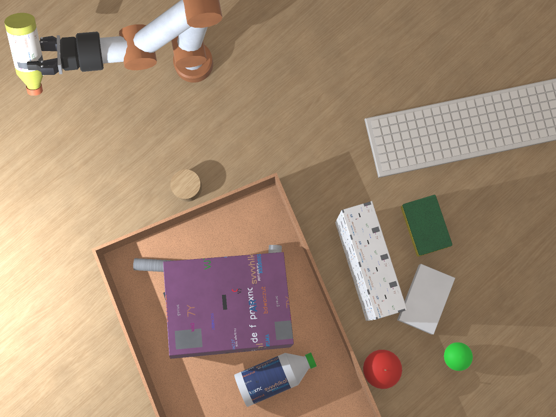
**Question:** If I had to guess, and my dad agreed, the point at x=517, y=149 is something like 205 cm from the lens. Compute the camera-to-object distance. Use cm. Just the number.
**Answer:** 168

